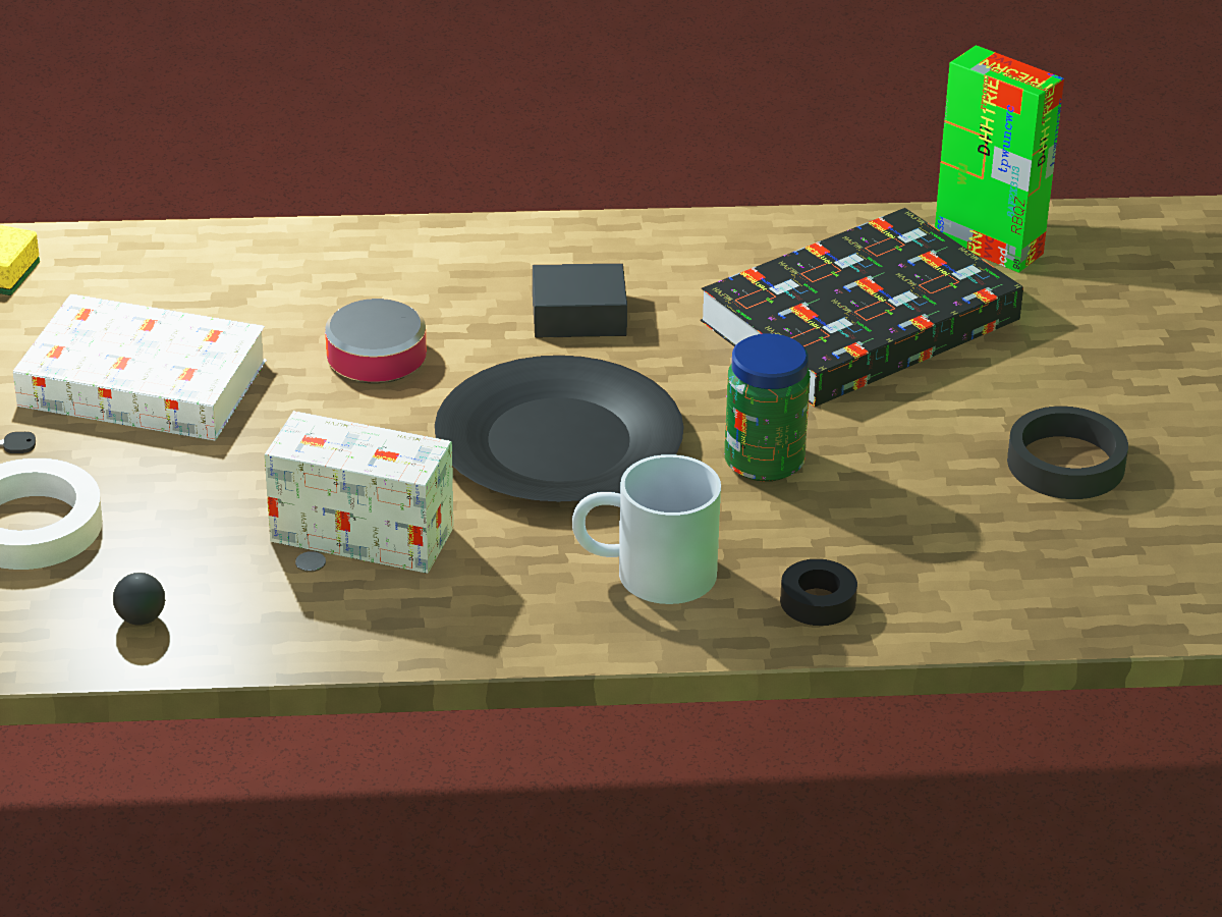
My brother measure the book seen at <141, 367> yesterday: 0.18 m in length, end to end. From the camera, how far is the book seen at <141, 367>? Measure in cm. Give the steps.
True size ≈ 18.0 cm (given)
Edge pixels: (30, 348), (249, 385)
Size in pixels = sqrt((249 - 30)^2 + (385 - 348)^2) = 222 px
Focal length ≈ 3010 px
Distance from the camera = focal length * true size / size in pixels = 3010 * 18.0 / 222 = 244.1 cm
